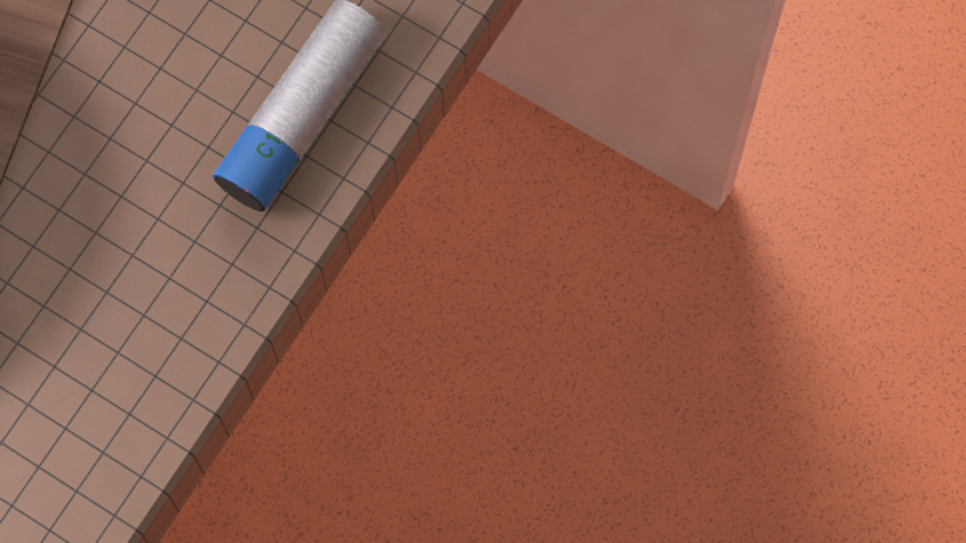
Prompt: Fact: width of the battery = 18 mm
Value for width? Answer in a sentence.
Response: In reality, the battery is 18 mm wide.

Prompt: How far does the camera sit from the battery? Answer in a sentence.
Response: The camera sees the battery at a depth of 730 mm.

